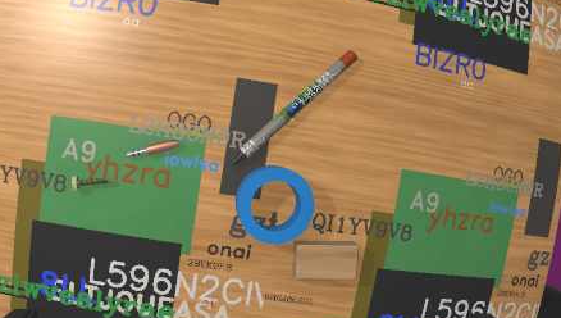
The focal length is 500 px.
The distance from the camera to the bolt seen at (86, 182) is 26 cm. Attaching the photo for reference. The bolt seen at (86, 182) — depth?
26 cm
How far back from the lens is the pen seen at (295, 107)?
About 27.5 cm
